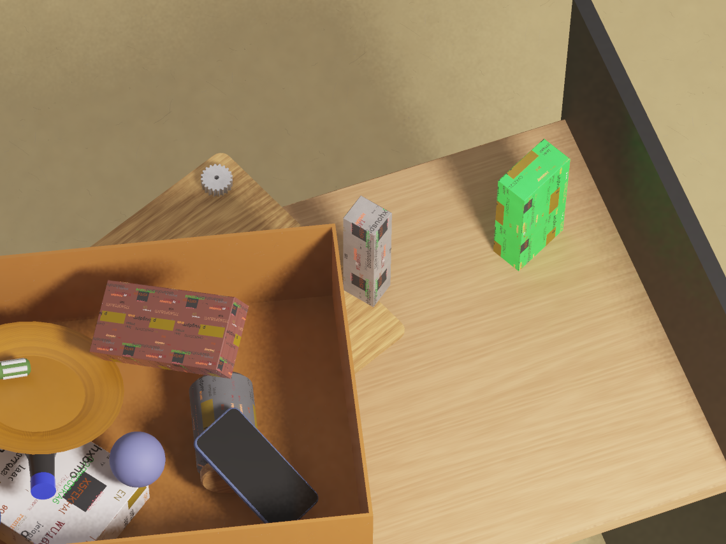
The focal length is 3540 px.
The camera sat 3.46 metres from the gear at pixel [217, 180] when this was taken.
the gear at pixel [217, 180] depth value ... 3.46 metres
